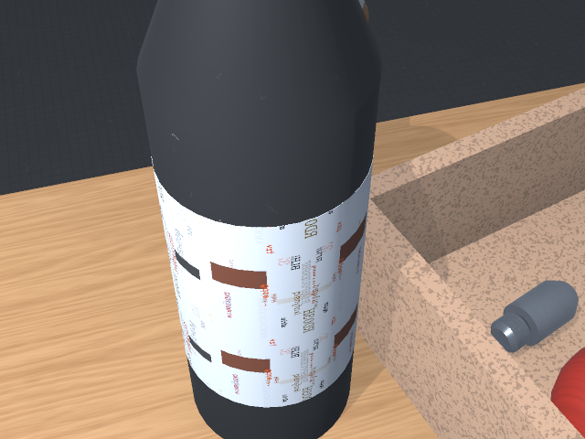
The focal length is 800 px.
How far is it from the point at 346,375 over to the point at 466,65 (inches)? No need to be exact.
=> 73
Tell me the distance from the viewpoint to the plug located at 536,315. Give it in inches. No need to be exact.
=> 15
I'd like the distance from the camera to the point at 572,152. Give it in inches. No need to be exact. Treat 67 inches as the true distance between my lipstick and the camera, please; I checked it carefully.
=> 17
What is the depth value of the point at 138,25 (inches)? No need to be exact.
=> 88
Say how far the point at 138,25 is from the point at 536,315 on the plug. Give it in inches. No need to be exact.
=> 79
